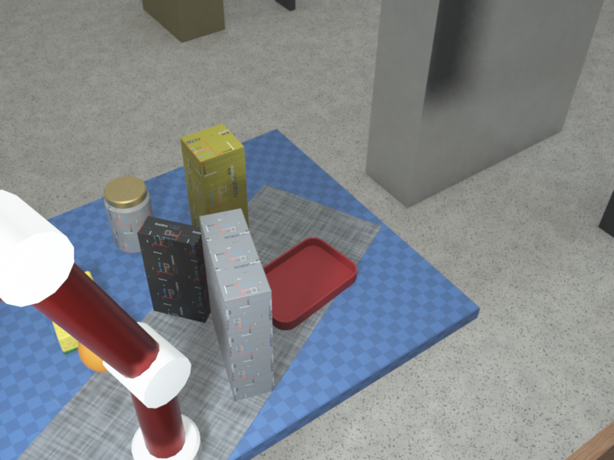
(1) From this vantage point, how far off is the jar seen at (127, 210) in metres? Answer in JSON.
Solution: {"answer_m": 1.103}
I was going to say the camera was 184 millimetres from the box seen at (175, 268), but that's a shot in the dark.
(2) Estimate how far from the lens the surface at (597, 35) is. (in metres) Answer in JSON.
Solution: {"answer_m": 3.311}
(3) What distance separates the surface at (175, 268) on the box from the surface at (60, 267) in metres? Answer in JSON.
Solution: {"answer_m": 0.444}
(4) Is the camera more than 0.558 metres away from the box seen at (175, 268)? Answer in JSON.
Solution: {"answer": true}
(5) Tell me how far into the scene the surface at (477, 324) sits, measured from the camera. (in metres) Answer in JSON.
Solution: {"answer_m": 2.044}
